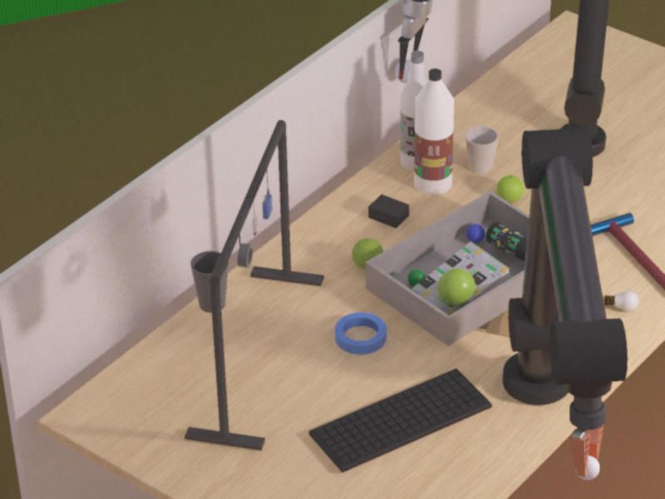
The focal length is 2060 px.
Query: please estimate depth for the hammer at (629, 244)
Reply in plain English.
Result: Estimated at 15.1 feet.
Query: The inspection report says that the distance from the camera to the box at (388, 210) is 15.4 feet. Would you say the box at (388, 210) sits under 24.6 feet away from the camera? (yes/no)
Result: yes
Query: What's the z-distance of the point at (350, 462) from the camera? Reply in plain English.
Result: Depth: 13.4 feet.
